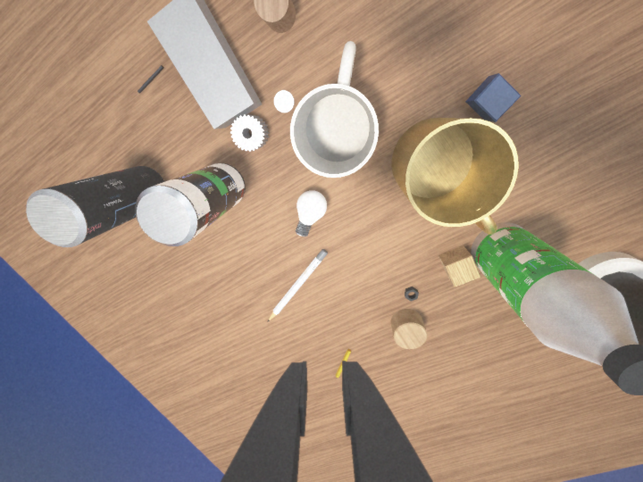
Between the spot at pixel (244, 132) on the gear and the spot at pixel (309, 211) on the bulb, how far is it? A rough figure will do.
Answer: approx. 11 cm
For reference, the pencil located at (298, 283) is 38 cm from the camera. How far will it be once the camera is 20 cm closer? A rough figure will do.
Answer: 18 cm
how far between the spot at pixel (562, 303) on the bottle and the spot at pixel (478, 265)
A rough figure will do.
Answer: approx. 12 cm
